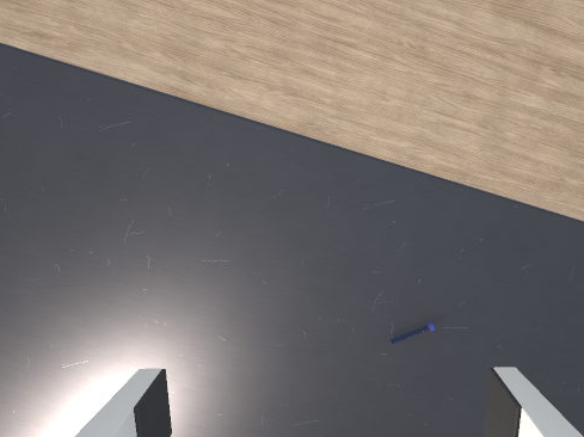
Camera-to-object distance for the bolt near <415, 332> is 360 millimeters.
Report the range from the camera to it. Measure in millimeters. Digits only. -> 360
